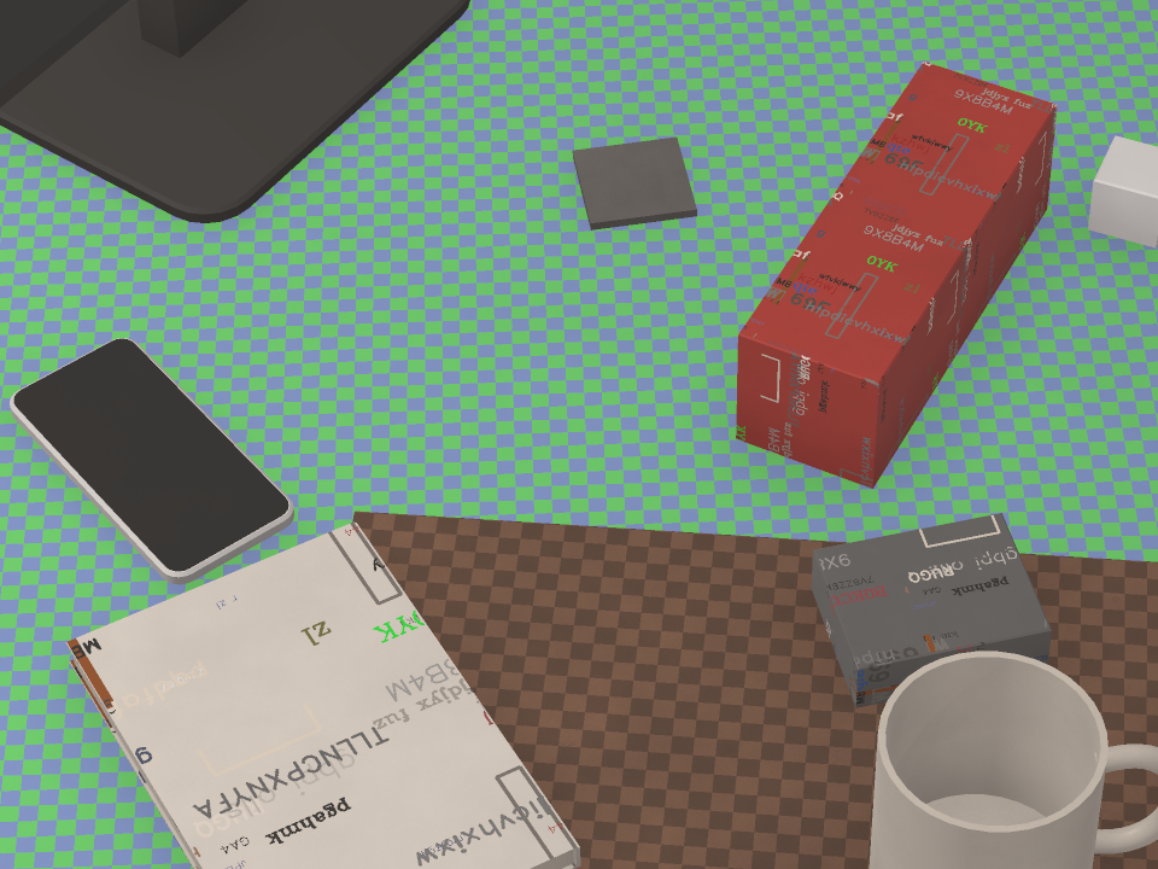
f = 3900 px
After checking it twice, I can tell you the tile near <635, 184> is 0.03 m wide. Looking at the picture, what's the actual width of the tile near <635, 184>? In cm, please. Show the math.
Actual span = 3.0 cm (from the question)
Answer: 3.0 cm
